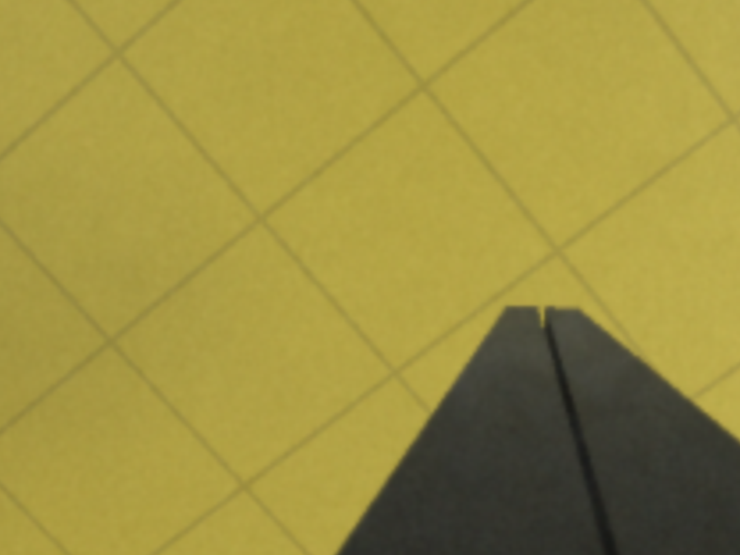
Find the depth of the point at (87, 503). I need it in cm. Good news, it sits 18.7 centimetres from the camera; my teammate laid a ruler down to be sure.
18.7

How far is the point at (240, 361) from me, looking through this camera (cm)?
17.5

